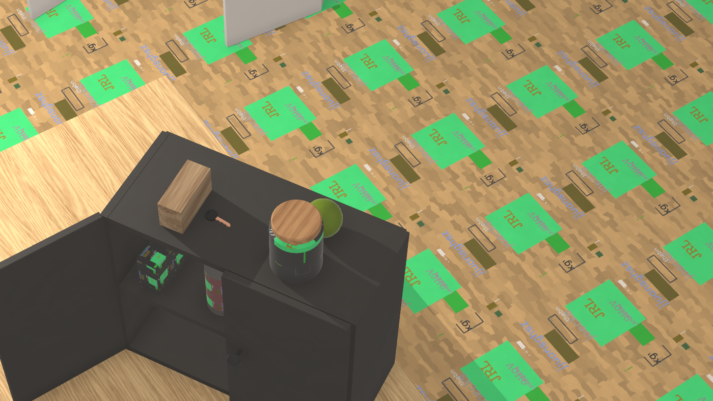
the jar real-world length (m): 0.14
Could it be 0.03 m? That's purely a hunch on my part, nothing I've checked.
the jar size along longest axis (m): 0.14
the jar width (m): 0.09
